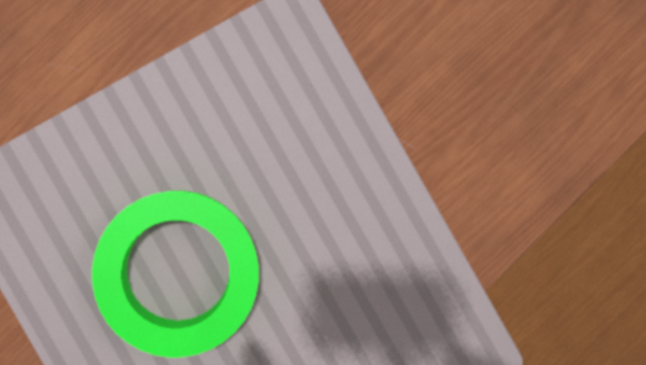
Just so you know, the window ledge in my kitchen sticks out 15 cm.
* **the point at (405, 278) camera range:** 42.1 cm
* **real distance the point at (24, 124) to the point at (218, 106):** 14.4 cm
